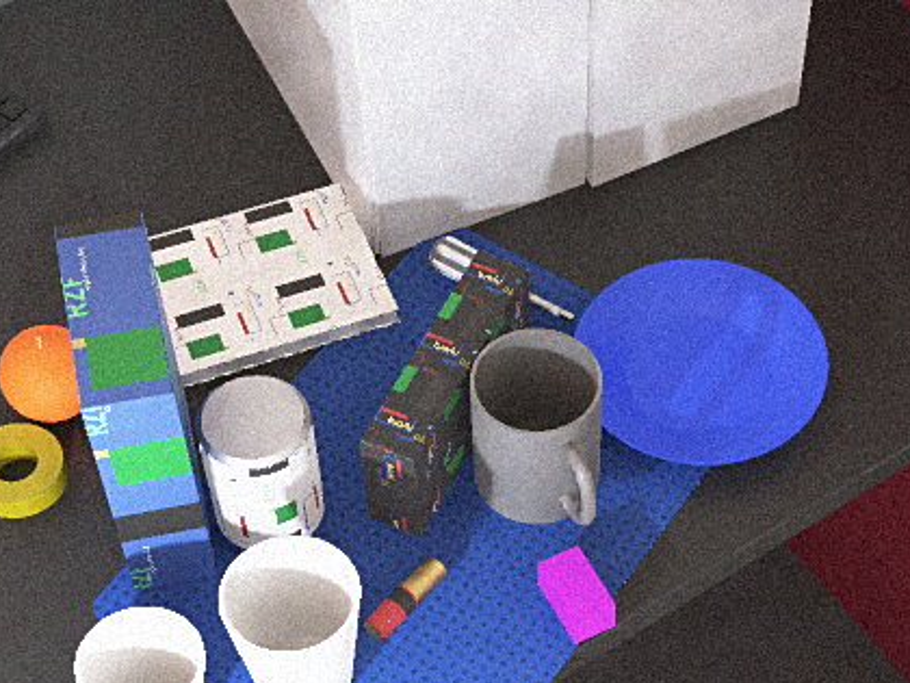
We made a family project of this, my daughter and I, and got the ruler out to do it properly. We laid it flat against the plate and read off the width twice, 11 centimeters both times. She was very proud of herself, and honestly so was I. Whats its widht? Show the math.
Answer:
Real size ~ 11.0 cm (given)
No estimate is needed, so the answer is 11.0 cm.
